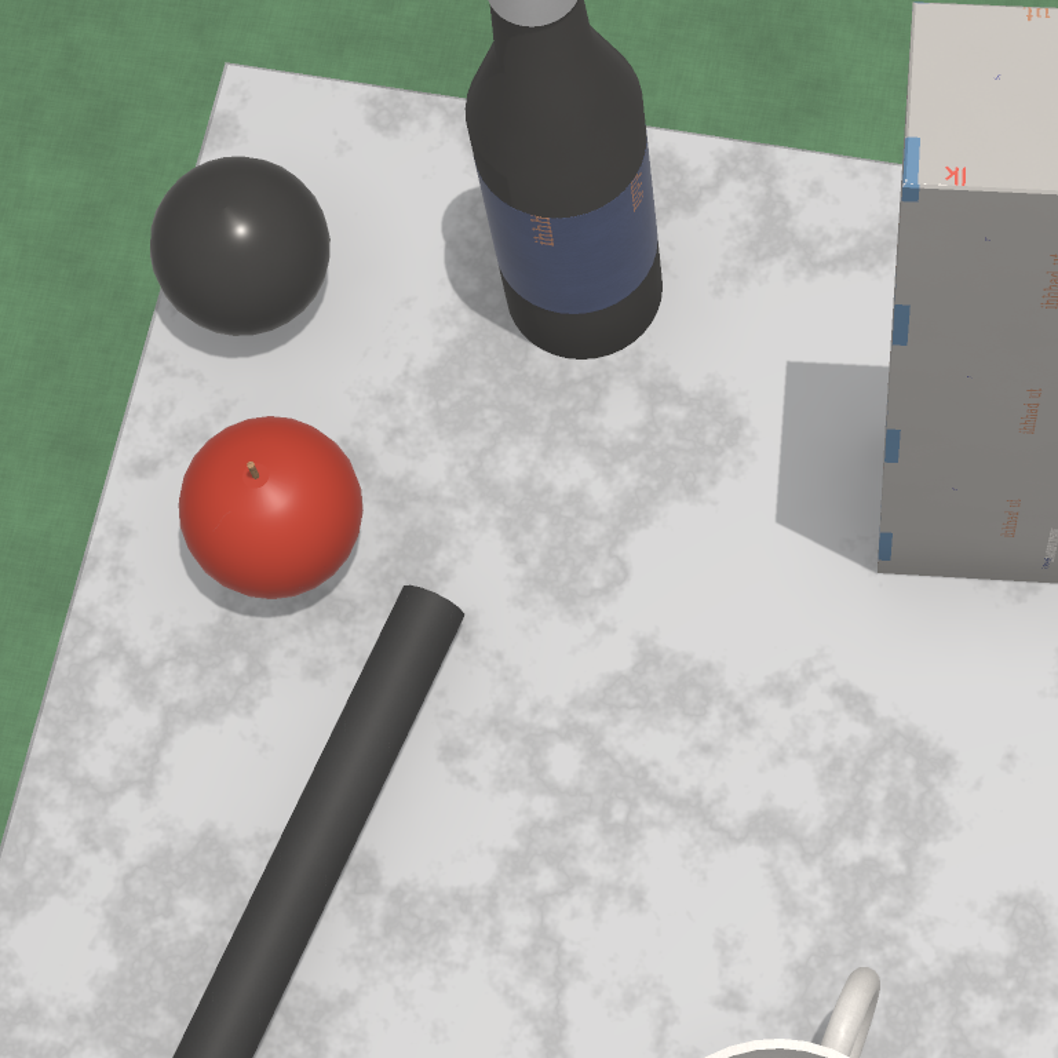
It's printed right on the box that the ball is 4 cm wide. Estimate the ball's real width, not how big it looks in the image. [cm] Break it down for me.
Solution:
Real size = 4.0 cm, as given
So the width is 4.0 cm.
